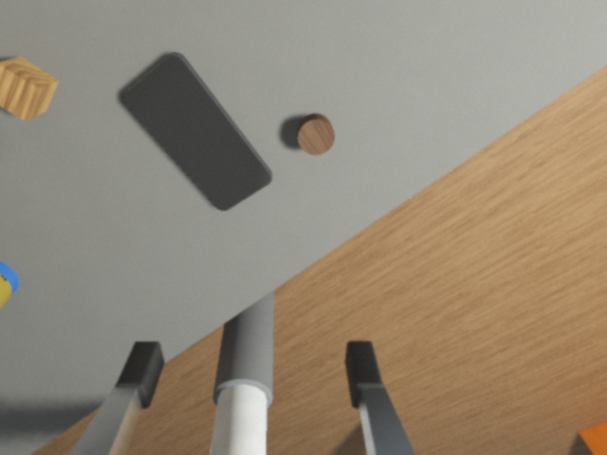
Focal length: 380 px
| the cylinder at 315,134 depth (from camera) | 358 millimetres |
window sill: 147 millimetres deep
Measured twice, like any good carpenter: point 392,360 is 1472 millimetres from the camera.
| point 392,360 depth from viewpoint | 1472 millimetres |
